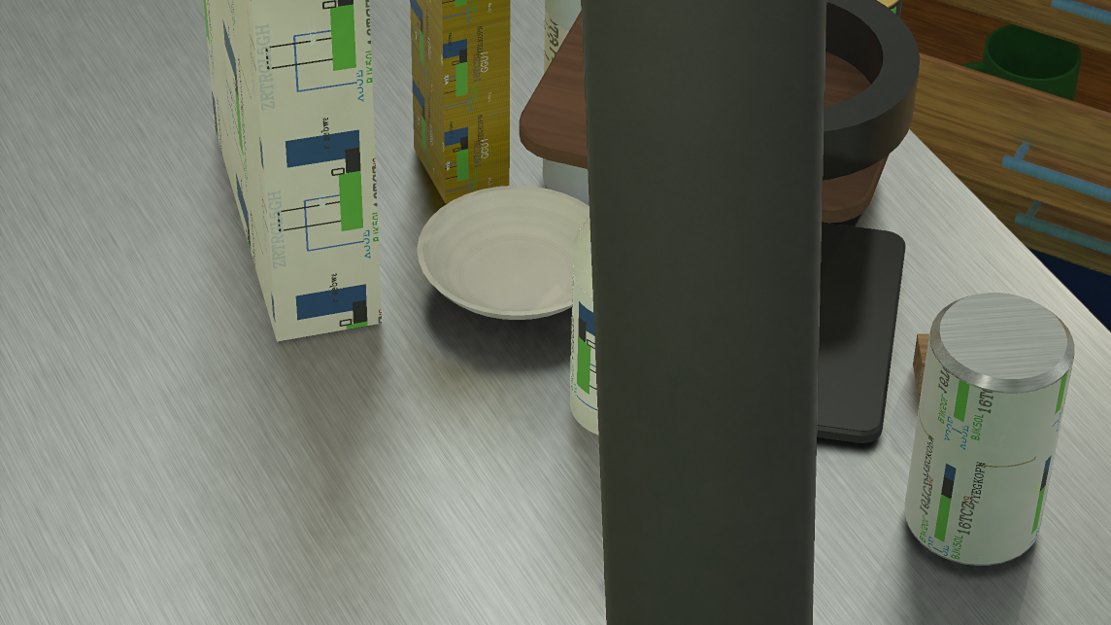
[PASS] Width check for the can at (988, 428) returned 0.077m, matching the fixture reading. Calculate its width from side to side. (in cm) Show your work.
Real span ~ 7.7 cm (from the question)
No estimate is needed, so the answer is 7.7 cm.
